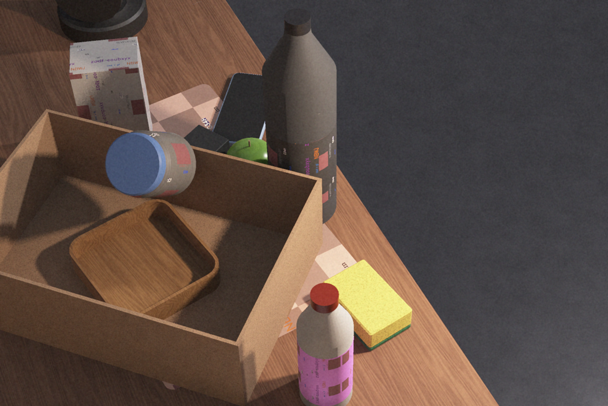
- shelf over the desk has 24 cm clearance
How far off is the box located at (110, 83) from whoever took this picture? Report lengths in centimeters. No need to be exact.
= 140
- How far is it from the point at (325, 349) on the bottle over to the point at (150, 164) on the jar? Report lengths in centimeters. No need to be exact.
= 31
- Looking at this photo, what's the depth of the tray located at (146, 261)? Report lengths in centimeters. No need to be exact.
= 137
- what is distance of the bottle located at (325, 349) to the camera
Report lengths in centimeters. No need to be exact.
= 113
